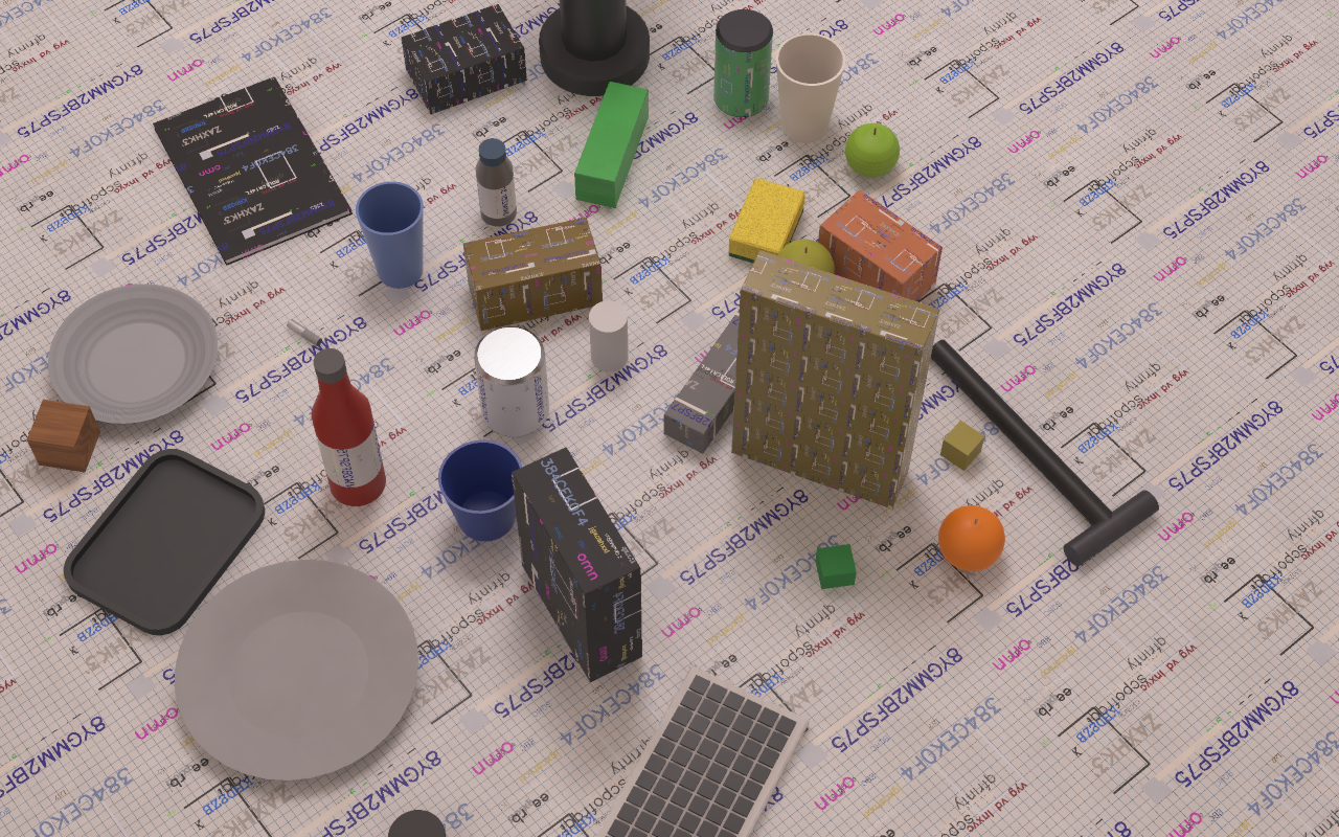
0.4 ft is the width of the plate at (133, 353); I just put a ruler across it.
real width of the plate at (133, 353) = 0.4 ft.
